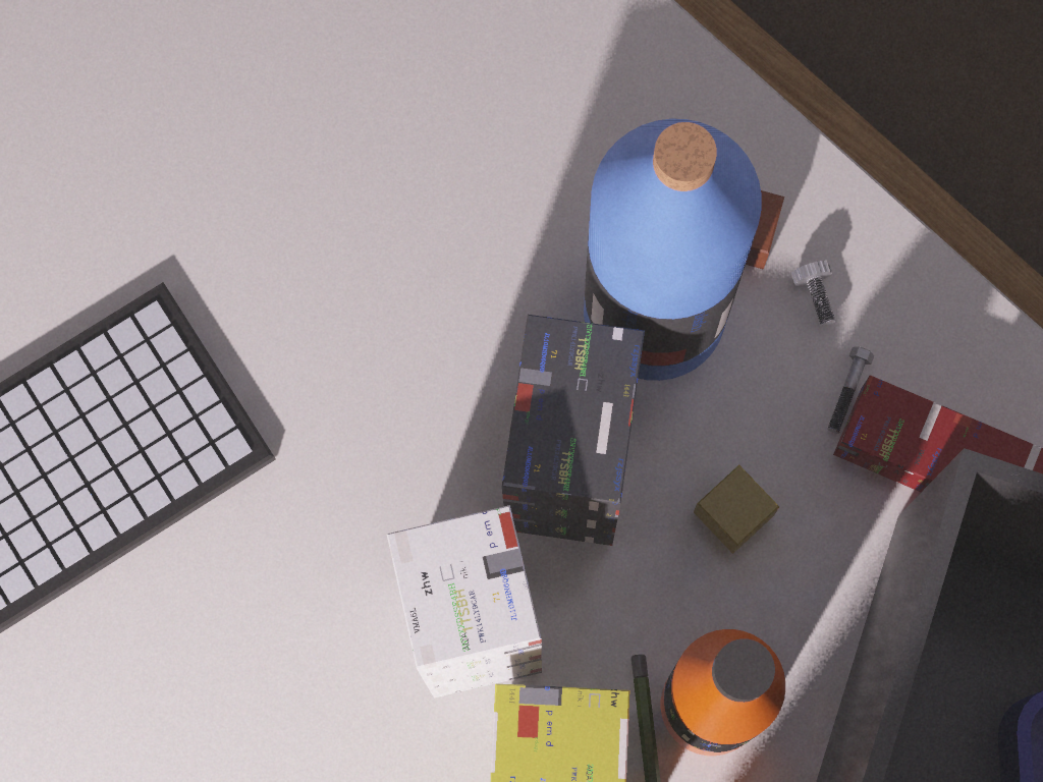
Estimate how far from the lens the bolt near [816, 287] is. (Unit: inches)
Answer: 54.3 inches from the camera.
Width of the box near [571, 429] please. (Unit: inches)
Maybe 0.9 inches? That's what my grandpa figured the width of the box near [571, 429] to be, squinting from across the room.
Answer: The box near [571, 429]: about 2.5 inches.
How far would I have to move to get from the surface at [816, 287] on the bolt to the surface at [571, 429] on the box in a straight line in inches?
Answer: They're about 9.3 inches apart.
